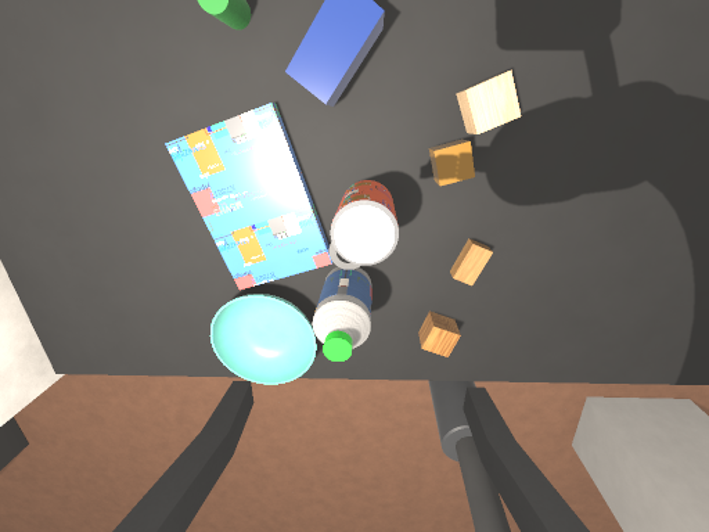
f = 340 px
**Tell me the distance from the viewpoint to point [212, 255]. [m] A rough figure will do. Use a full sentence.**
In camera coordinates, point [212, 255] has a depth of 0.47 m.

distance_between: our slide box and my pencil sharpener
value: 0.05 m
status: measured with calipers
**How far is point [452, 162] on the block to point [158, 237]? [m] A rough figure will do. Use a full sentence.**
Going straight from point [452, 162] on the block to point [158, 237] covers 0.4 m.

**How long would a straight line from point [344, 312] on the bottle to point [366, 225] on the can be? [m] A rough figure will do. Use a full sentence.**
The 3D distance between point [344, 312] on the bottle and point [366, 225] on the can comes to 0.1 m.

